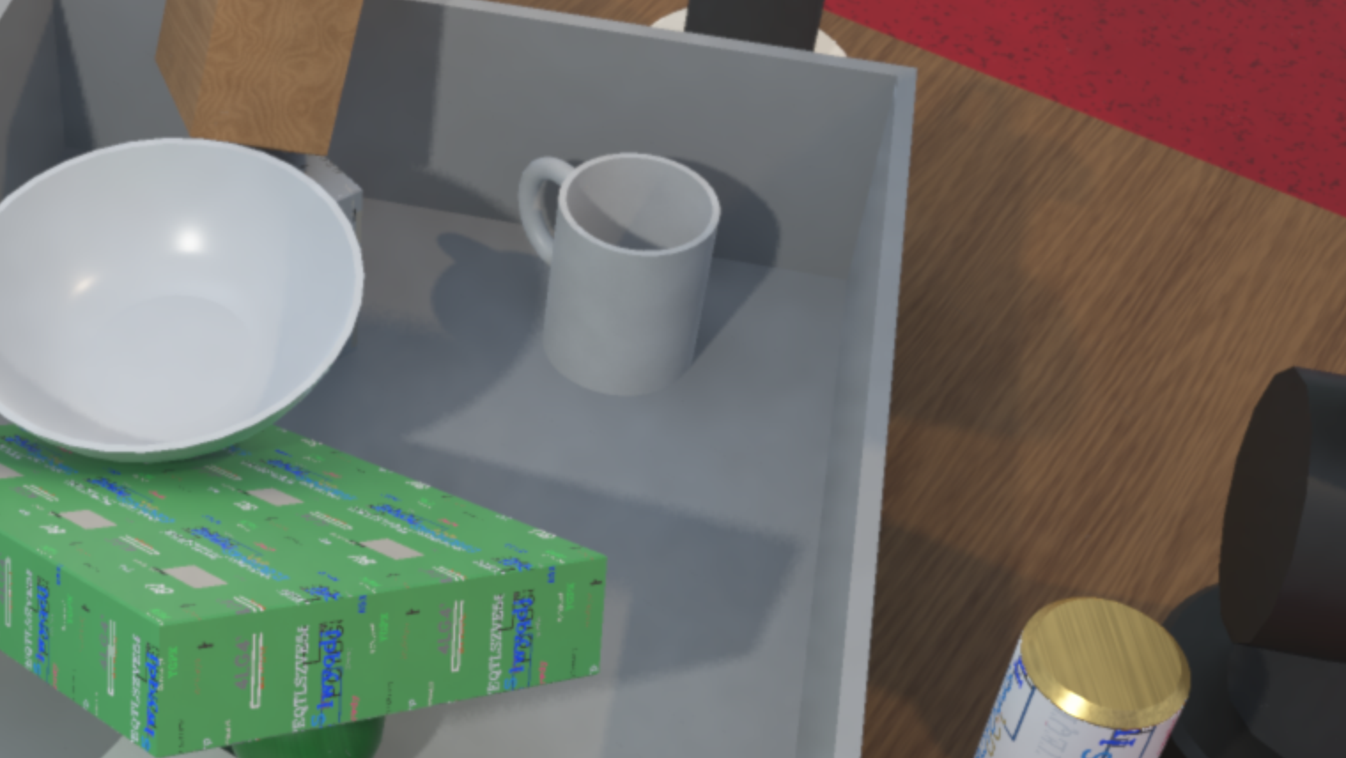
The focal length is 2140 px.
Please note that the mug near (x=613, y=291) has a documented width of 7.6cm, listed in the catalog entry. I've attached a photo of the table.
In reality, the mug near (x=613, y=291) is 7.6cm wide.
